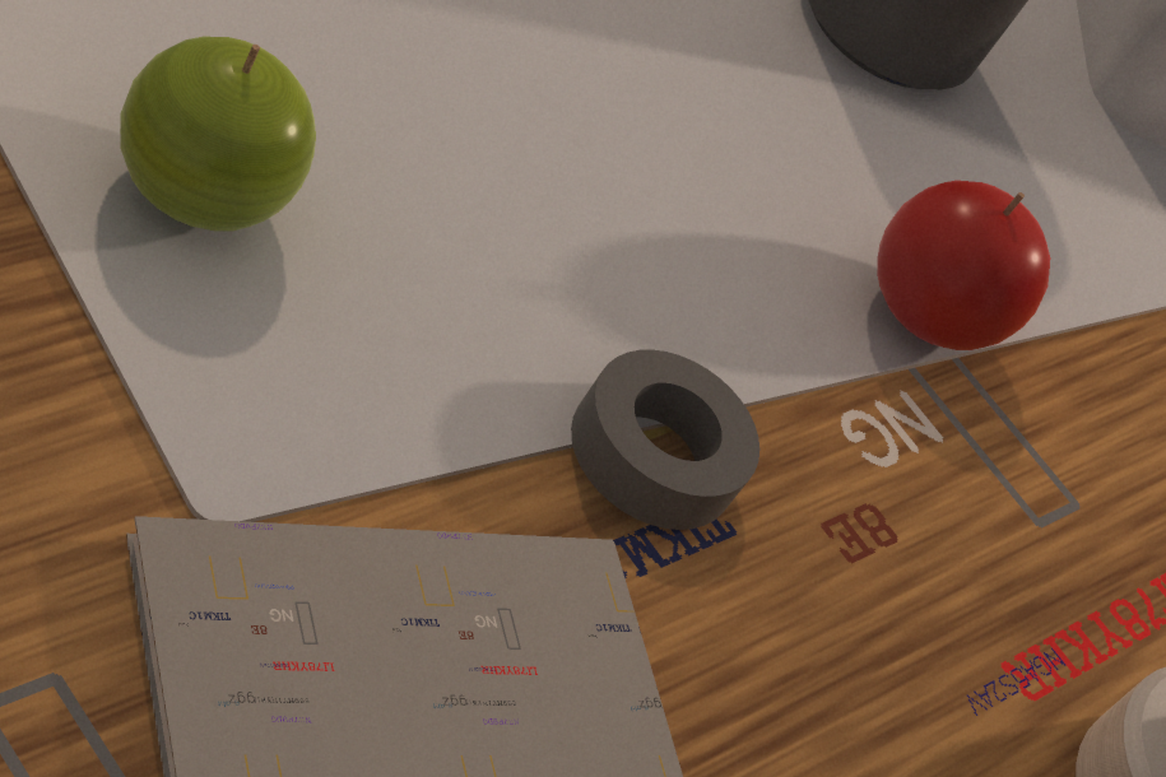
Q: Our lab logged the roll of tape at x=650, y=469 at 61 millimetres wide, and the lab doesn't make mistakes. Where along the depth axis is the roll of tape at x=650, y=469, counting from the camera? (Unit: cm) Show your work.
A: Real size ≈ 6.1 cm (as stated)
Endpoints: (591, 387), (738, 492)
Apparent size = √((738 - 591)² + (492 - 387)²) = 181 px
Focal length ≈ 2290 px
Depth = focal length × real size / apparent size = 2290 × 6.1 / 181 = 77.2 cm
